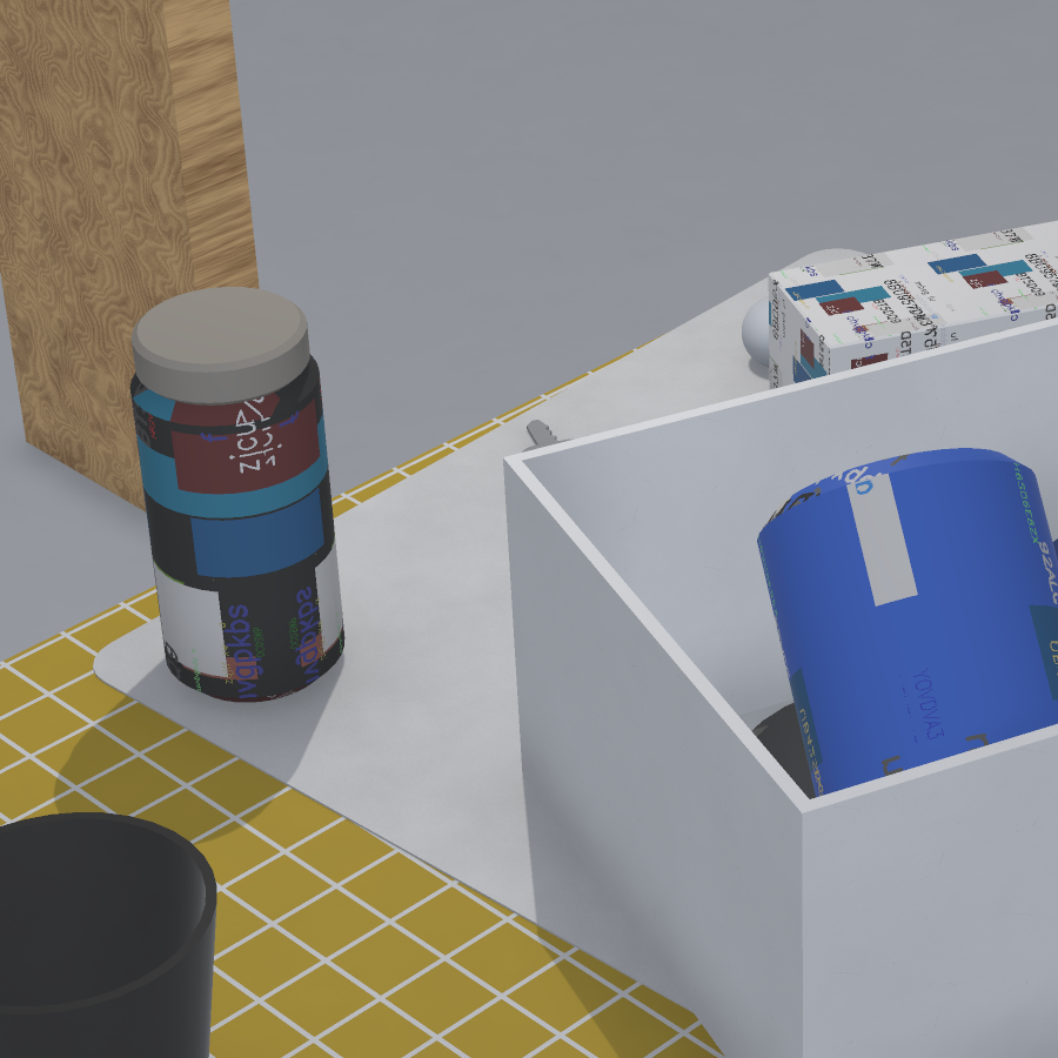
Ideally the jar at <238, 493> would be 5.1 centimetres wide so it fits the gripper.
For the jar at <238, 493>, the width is 5.9 centimetres.
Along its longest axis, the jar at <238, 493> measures 13.8 centimetres.
